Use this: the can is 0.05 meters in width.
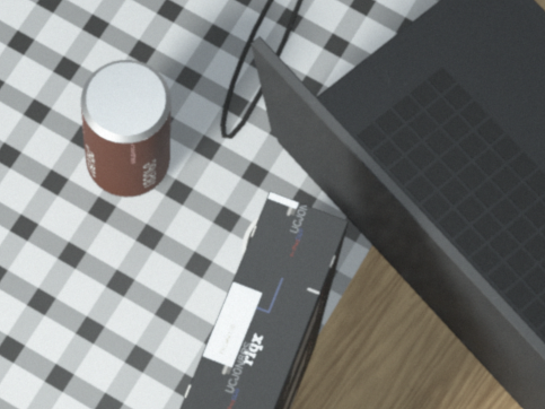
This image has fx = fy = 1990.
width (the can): 0.05 meters
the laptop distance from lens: 1.23 meters
